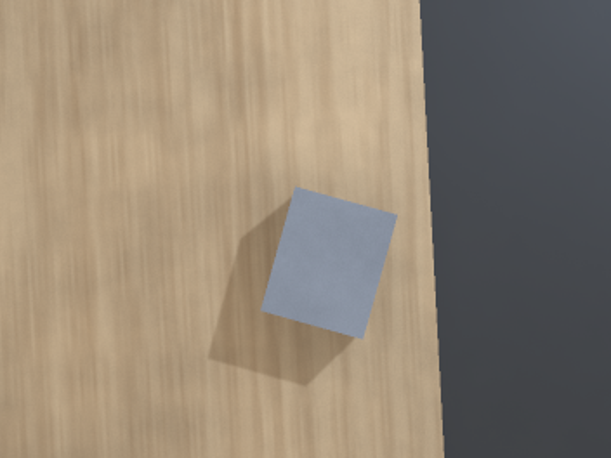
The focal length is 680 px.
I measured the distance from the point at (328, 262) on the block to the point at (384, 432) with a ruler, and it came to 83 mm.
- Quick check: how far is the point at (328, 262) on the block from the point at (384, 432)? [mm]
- 83 mm.
